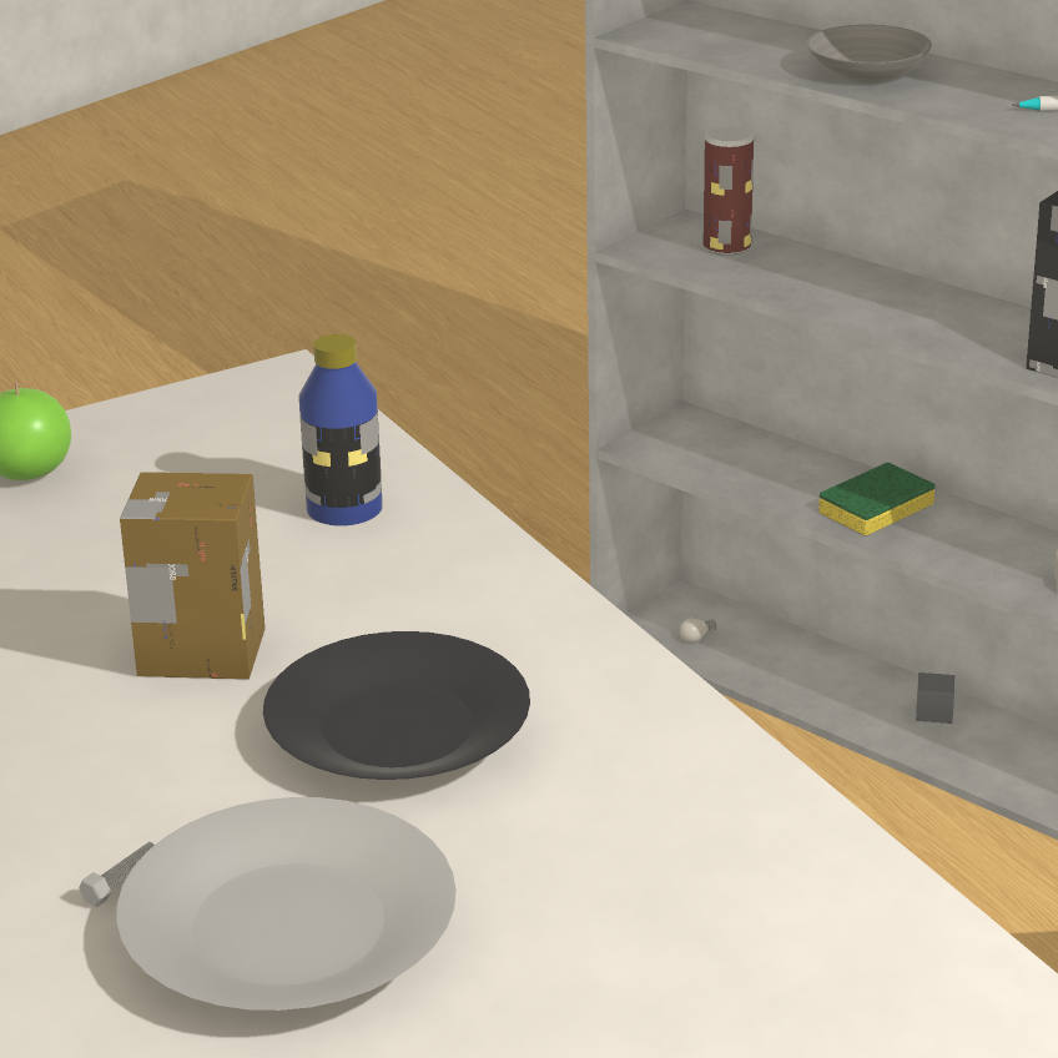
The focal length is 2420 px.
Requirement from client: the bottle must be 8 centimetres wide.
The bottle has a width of 5 centimetres.
